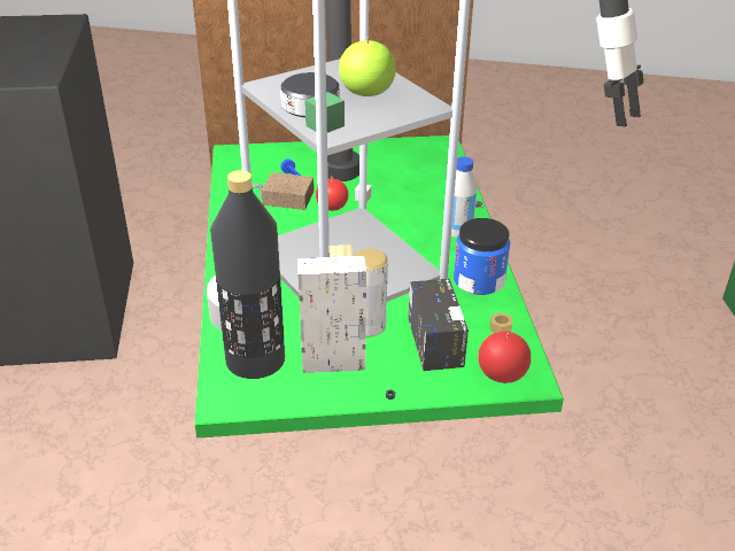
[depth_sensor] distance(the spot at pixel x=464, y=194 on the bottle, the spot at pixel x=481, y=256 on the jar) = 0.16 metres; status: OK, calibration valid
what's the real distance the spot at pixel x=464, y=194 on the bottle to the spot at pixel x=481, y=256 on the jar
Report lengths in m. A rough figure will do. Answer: 0.16 metres
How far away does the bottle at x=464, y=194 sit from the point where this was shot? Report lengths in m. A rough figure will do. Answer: 1.4 metres
